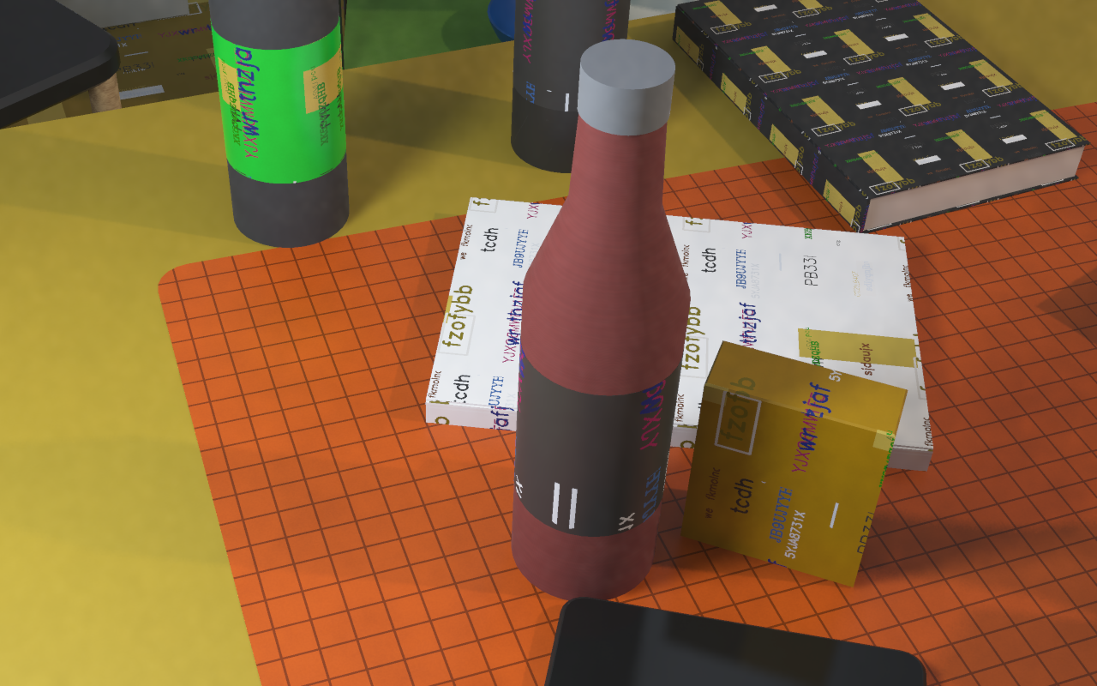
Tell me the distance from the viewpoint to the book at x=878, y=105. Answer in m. 0.85 metres
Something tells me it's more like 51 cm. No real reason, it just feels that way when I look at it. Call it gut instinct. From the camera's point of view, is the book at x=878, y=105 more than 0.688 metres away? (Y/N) Y
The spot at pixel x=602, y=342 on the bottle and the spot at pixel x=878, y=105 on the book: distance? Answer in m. 0.398 metres
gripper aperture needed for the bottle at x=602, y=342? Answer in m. 0.058 metres
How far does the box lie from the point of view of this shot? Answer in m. 0.587 metres
